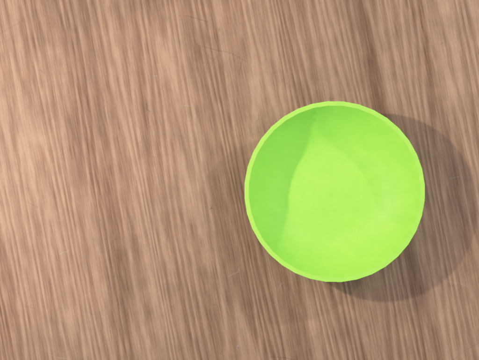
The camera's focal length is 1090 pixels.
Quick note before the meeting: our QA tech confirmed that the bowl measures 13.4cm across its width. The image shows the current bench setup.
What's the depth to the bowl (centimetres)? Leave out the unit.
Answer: 84
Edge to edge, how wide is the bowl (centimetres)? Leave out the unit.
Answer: 13.4
